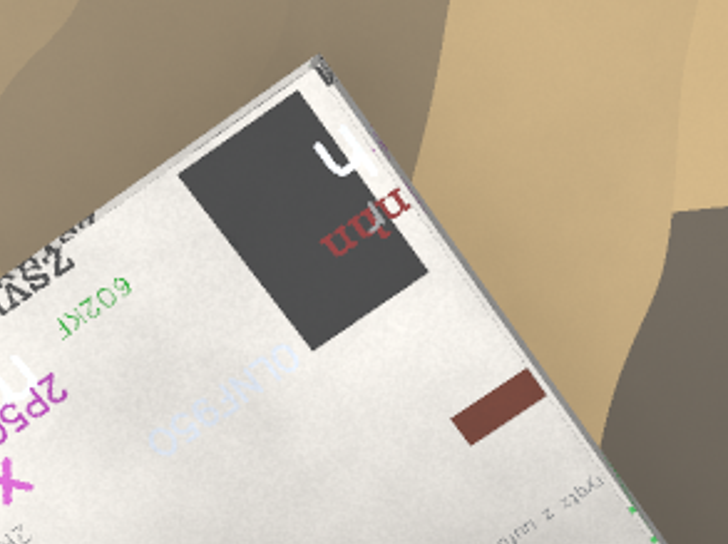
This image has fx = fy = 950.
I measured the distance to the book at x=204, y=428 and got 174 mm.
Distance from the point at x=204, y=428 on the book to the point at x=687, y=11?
It comes to 119 mm.
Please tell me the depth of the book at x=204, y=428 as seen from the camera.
Using the given value, 174 mm.
